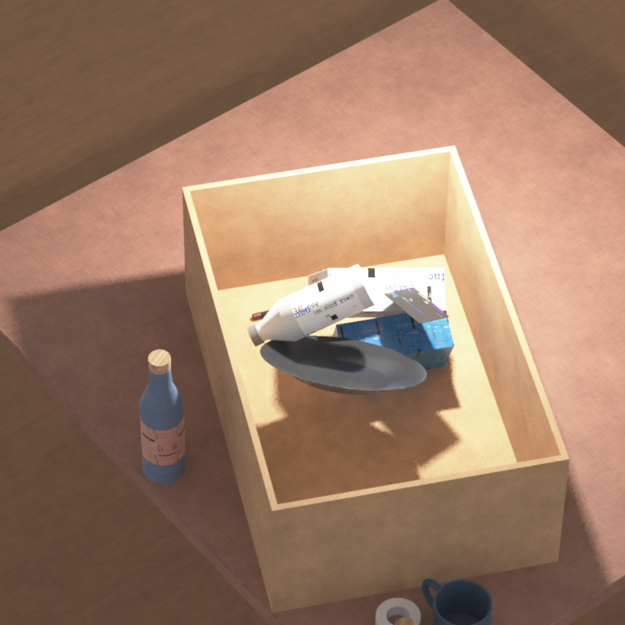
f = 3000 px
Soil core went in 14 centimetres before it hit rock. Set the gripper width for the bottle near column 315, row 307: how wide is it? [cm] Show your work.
Depth ≈ 415.3 cm
Endpoints: (300, 290), (318, 330)
Size in pixels = sqrt((318 - 300)^2 + (330 - 290)^2) = 44 px
Real size = depth * size in pixels / focal length = 415.3 * 44 / 3000 = 6.1 cm
